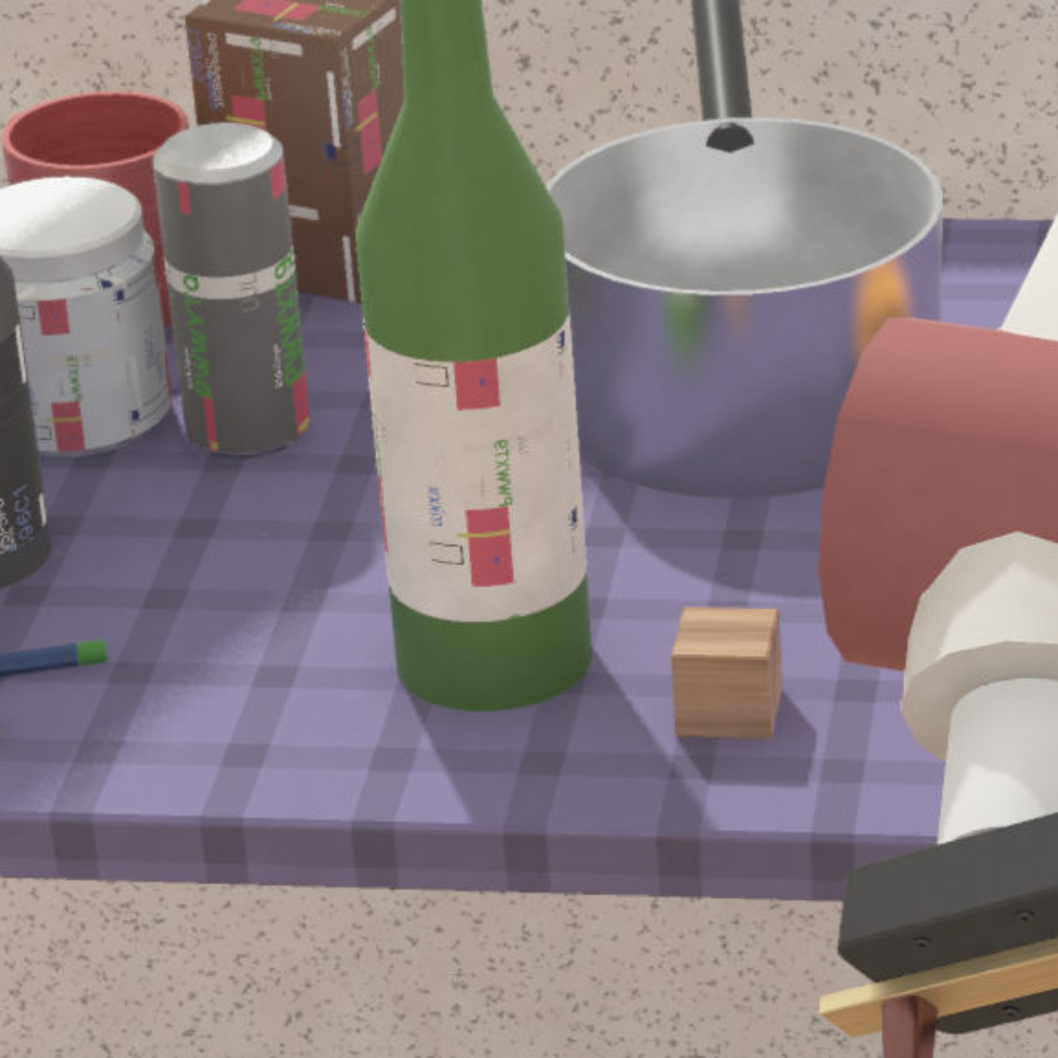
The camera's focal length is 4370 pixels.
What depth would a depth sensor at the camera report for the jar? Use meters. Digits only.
1.81

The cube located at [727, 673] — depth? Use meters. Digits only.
1.62

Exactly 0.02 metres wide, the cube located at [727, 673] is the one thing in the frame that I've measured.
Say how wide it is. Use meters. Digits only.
0.02

